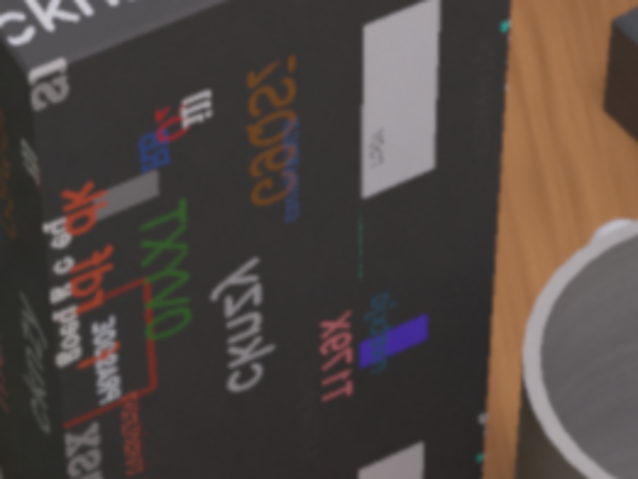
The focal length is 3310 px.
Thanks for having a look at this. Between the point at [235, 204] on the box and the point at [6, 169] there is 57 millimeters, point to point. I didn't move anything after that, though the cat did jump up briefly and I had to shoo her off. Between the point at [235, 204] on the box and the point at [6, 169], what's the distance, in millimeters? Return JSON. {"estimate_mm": 57}
